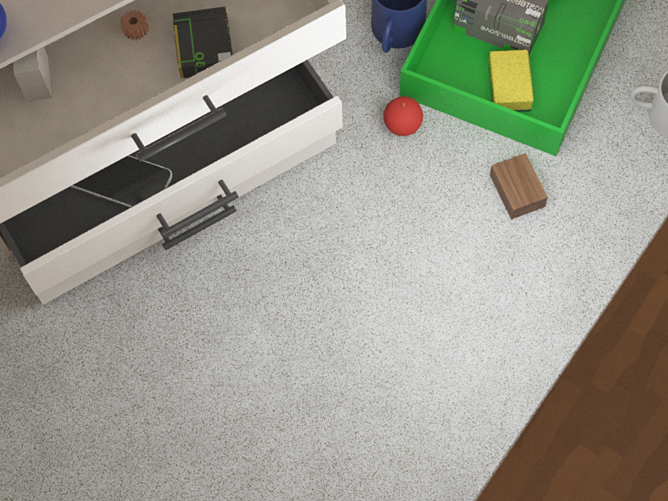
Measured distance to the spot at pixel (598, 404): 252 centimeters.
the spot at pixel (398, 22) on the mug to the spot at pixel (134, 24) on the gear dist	45 centimeters
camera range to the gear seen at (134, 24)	151 centimeters
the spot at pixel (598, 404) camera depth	252 centimeters
